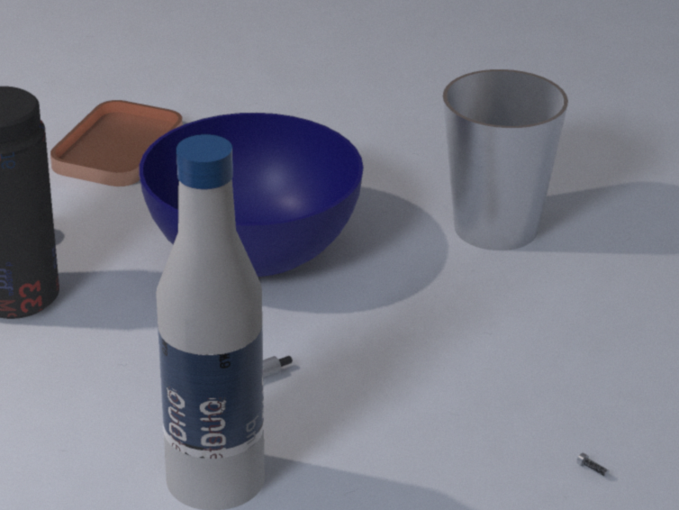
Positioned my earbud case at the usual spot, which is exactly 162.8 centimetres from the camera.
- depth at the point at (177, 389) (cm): 100.6
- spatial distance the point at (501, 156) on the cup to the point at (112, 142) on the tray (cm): 34.6
